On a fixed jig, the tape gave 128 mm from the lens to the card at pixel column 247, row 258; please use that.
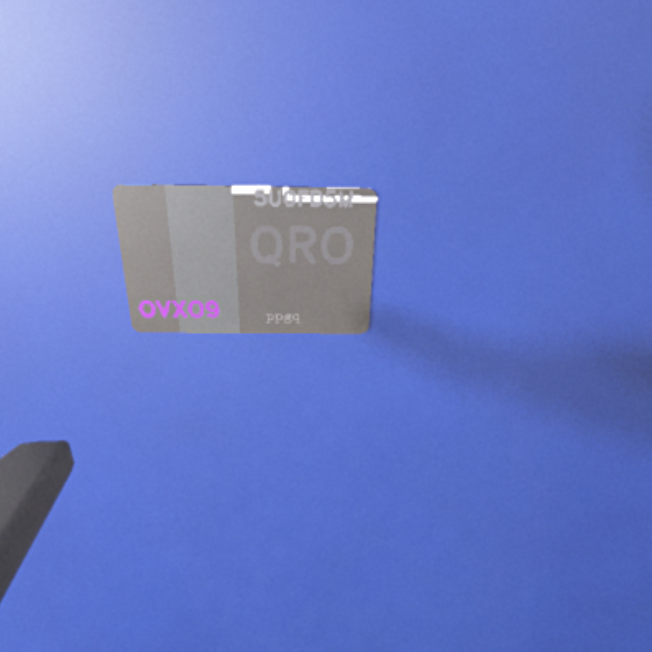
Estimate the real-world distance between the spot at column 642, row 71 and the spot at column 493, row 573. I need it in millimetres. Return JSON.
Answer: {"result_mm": 159}
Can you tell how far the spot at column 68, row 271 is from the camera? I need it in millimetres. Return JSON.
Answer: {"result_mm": 129}
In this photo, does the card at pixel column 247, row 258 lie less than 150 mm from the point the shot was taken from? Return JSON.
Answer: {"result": true}
